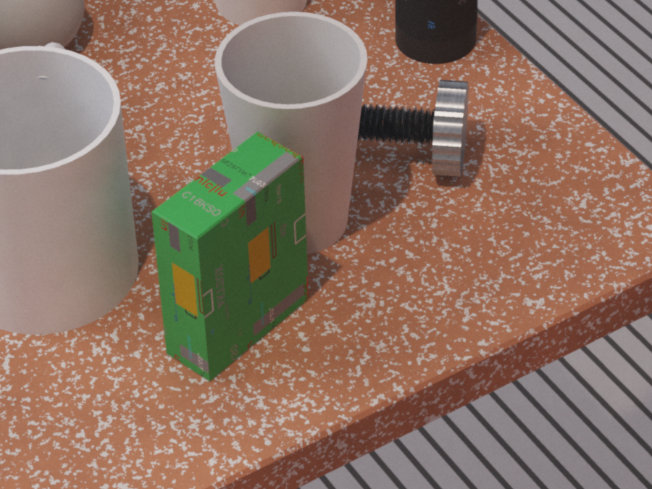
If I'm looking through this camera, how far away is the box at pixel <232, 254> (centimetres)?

97.2 cm from the camera.

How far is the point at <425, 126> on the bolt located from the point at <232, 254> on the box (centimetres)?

16.1 cm or so.

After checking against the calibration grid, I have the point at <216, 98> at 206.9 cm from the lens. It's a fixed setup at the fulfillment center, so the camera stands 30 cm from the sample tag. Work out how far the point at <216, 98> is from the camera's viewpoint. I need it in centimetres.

It's 206.9 cm.

